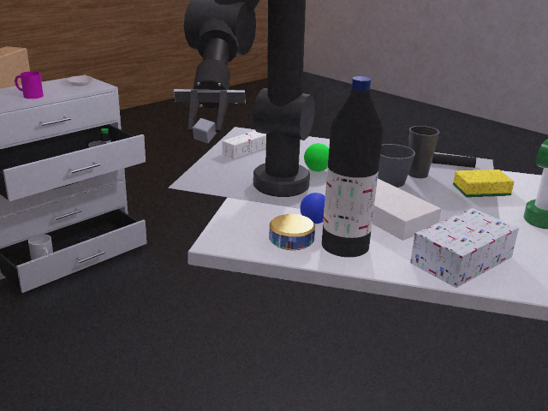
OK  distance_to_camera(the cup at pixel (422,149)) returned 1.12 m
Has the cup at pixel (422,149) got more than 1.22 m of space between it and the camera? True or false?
false
